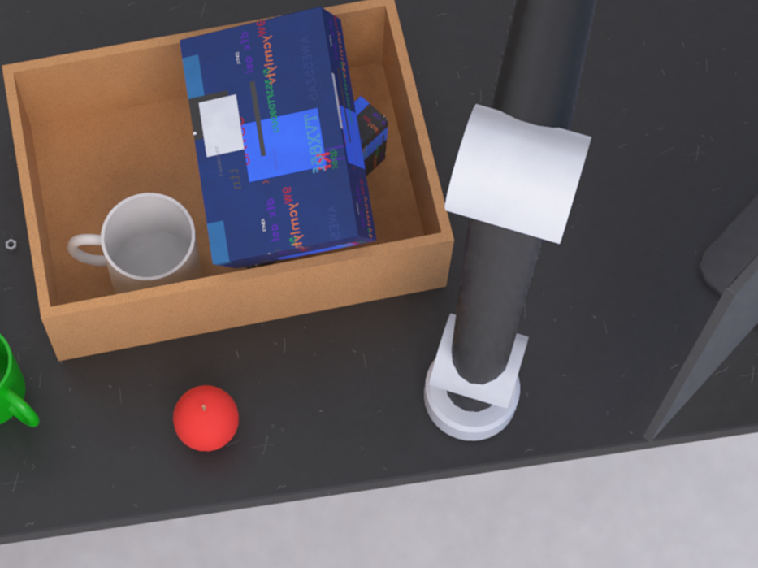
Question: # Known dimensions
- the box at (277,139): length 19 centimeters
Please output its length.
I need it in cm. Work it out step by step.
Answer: Real size = 19.0 cm (from the question)
No estimate is needed, so the answer is 19.0 cm.
